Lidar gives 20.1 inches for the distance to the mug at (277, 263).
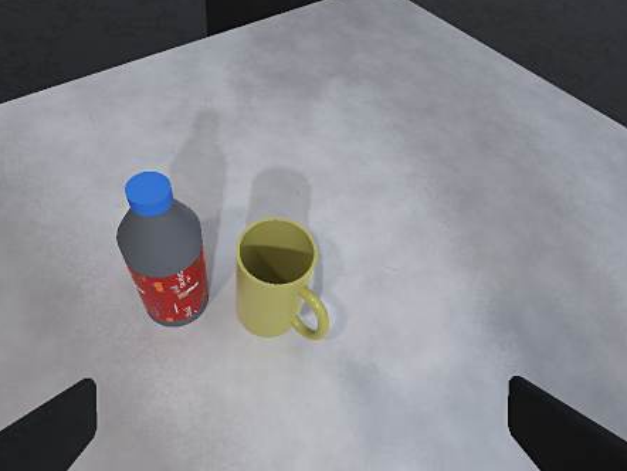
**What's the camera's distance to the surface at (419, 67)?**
Seen from the camera, the surface at (419, 67) lies at a depth of 35.5 inches.

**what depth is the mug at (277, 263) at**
Relative to the camera, the mug at (277, 263) sits at a depth of 20.1 inches.

